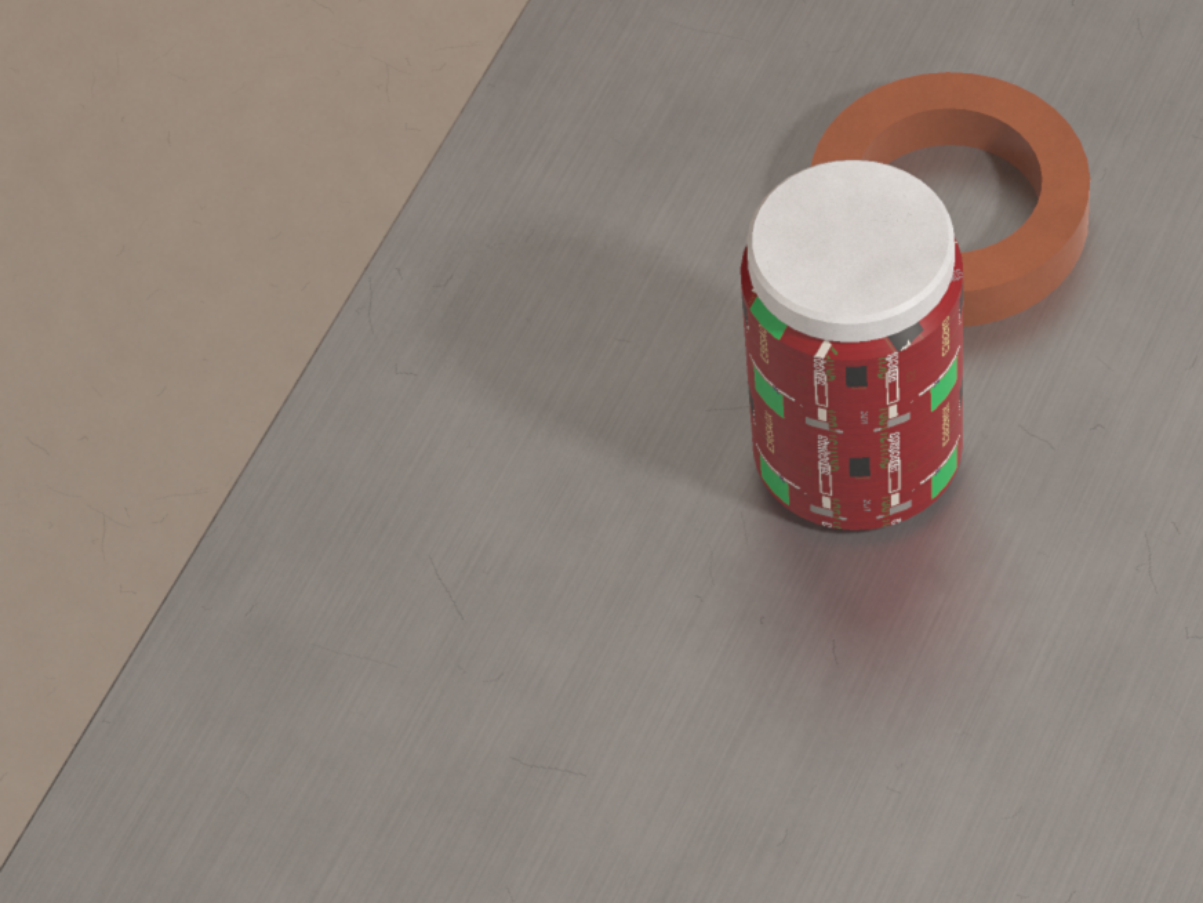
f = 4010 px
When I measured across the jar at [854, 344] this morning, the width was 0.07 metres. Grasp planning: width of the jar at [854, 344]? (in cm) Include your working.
True size = 7.0 cm (as stated)
So the width is 7.0 cm.
